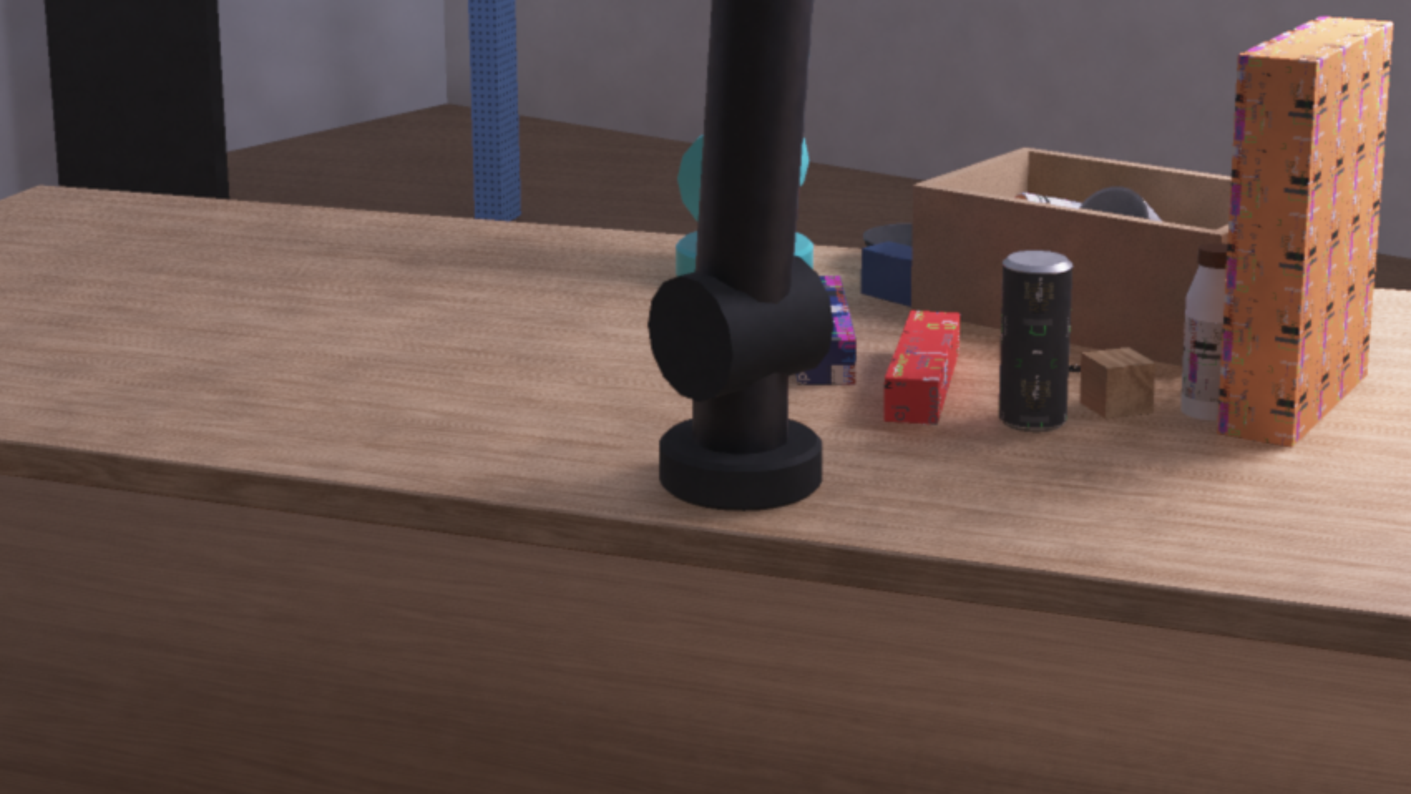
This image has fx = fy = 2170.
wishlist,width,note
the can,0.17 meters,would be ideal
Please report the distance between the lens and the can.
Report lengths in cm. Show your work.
Real size ≈ 5.2 cm
Edges: (1002, 340), (1070, 342)
Size in pixels = √((1070 - 1002)² + (342 - 340)²) = 68 px
Distance from the camera = focal length × real size / size in pixels = 2170 × 5.2 / 68 = 165.9 cm
